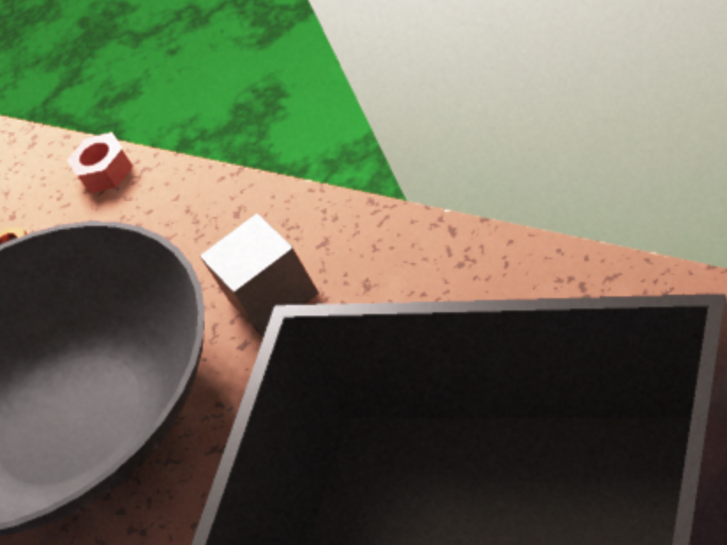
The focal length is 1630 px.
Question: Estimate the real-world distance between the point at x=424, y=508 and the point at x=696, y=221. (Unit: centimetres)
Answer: 62

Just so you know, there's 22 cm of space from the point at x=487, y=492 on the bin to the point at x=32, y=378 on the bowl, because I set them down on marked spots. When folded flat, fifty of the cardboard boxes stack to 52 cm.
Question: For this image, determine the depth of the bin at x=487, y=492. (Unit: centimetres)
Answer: 58

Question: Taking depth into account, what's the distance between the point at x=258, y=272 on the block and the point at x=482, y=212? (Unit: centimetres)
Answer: 61

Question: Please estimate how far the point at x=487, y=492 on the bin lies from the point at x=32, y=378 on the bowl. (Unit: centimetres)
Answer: 22

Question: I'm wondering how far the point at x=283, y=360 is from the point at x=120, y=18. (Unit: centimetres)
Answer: 183

